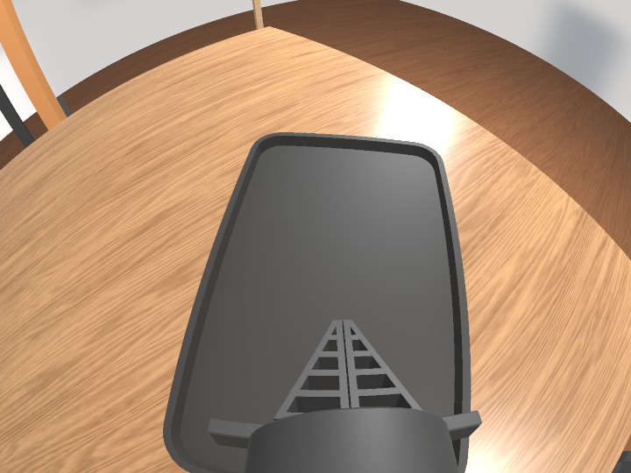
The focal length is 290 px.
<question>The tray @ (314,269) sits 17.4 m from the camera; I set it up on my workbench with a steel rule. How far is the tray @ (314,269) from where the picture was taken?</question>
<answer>17.4 m can't be right. It looks like about 17.4 centimeters.</answer>
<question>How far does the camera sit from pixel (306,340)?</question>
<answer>It's about 15 centimeters away.</answer>
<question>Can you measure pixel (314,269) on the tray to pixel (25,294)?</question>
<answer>Estimated: 25.8 centimeters.</answer>
